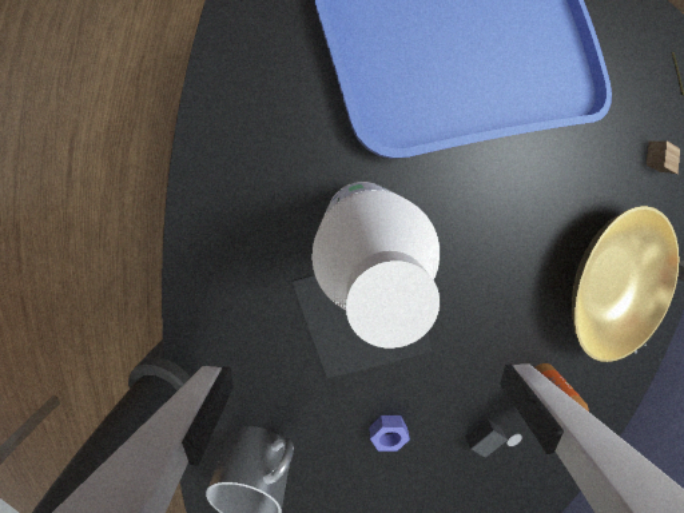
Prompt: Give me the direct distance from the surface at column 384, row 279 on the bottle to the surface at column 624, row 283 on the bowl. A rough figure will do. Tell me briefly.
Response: About 38 cm, straight-line.

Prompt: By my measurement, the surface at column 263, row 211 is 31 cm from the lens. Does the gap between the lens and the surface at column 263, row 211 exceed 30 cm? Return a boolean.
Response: true

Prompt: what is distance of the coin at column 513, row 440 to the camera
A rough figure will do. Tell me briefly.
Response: 38 cm.

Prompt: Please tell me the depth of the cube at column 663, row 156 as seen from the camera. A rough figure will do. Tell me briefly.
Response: That's 26 cm.

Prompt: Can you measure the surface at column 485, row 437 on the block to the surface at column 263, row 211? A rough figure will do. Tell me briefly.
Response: I get 36 cm.

